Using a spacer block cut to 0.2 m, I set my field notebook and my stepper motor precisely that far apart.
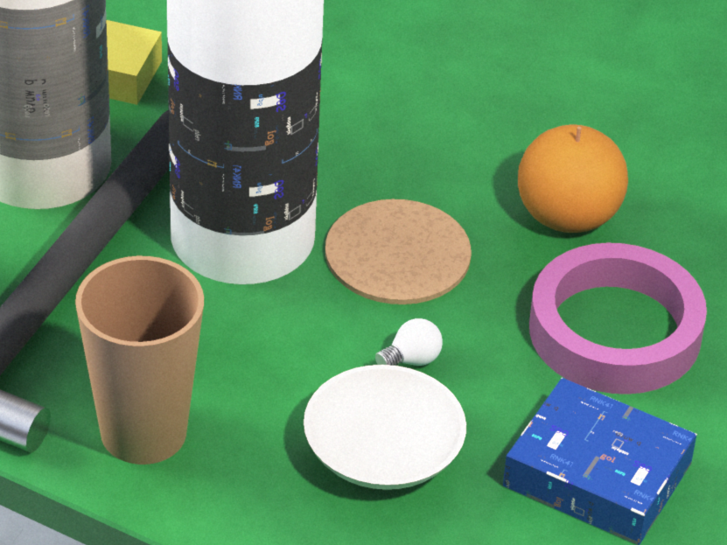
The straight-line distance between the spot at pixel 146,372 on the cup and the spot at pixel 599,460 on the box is 0.25 m.
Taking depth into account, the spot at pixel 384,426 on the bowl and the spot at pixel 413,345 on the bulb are 0.05 m apart.
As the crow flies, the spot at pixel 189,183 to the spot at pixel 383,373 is 0.16 m.
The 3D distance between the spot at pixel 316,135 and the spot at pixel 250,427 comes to 0.18 m.
